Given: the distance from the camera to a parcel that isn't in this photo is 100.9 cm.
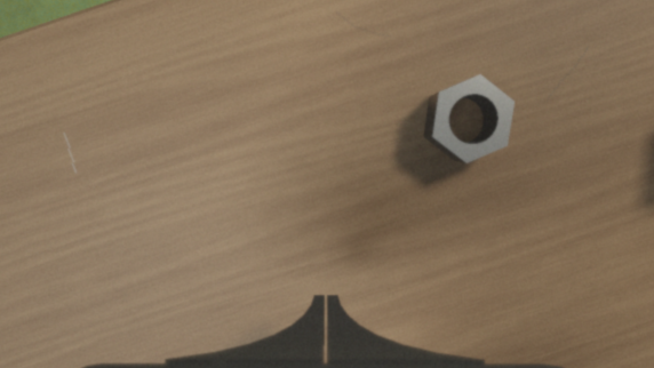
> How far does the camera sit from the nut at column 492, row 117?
About 14.7 cm
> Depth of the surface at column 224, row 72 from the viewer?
About 15.3 cm
